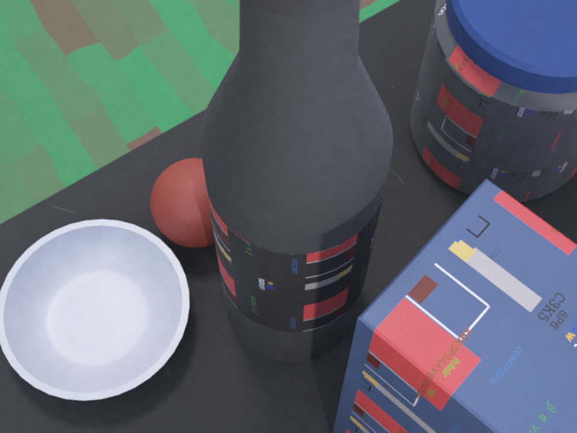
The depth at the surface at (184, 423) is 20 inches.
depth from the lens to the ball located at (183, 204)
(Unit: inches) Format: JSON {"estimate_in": 20.2}
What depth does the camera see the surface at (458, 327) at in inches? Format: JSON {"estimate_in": 12.8}
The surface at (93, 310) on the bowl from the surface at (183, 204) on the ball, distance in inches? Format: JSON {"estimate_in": 3.4}
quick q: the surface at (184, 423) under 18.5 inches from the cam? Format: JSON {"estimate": false}
